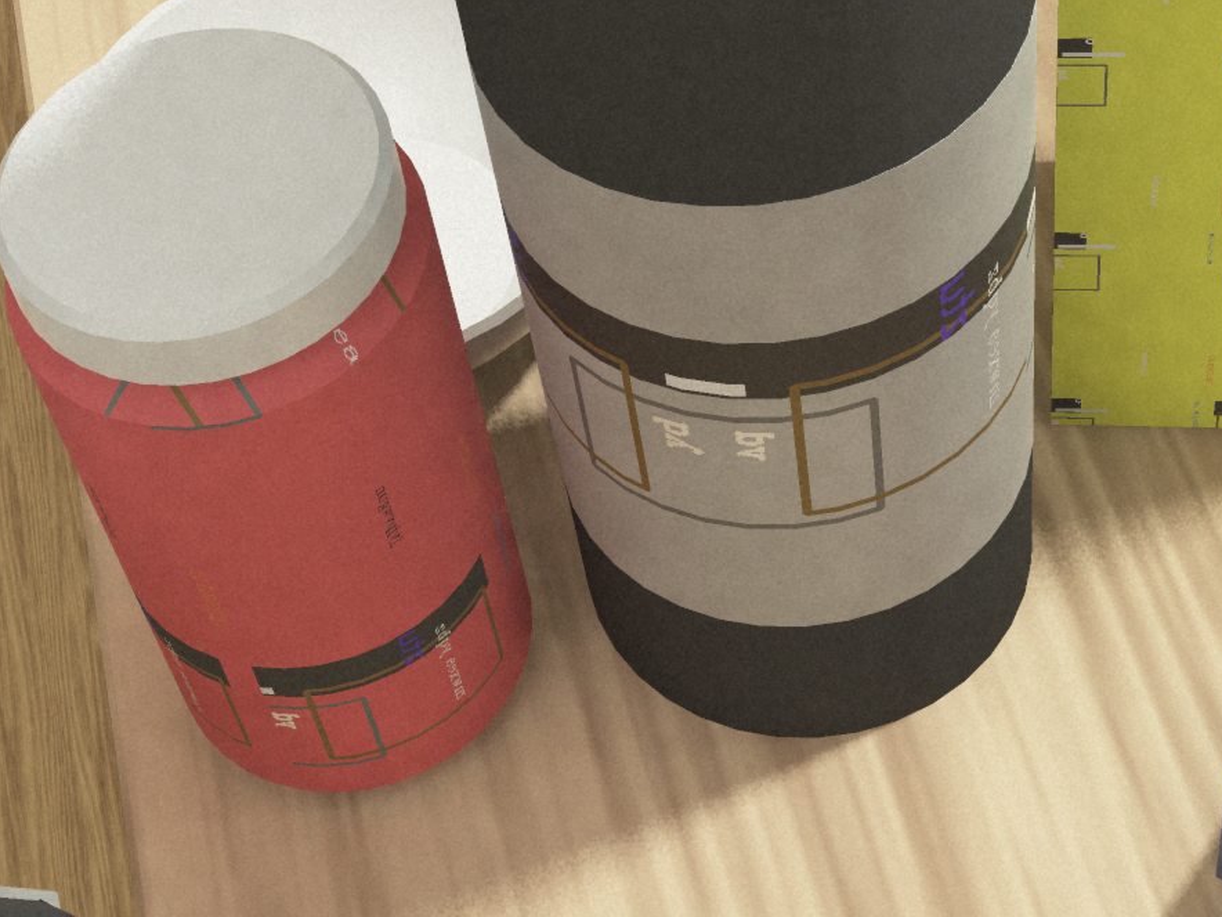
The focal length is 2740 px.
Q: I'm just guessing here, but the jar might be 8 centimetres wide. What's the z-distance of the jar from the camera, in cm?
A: I'd say 42.4 centimetres.
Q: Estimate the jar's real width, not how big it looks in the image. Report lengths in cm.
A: It's about 6.8 centimetres across.
